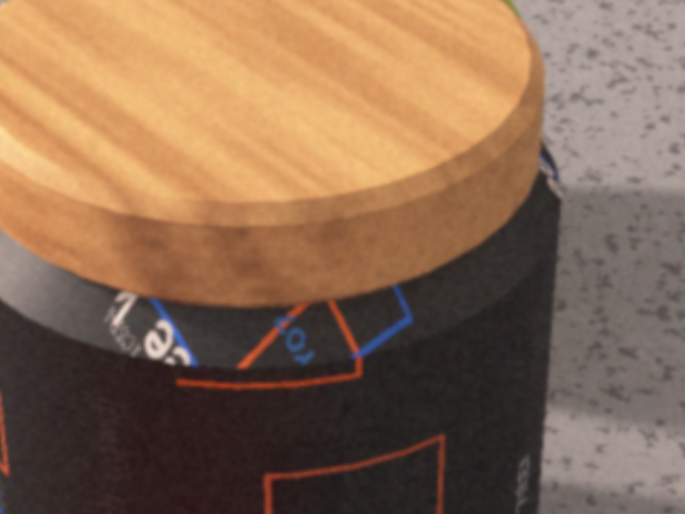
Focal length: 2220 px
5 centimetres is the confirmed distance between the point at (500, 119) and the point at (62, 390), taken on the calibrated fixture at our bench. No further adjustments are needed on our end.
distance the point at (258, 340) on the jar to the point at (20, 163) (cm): 3
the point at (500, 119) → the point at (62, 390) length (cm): 5
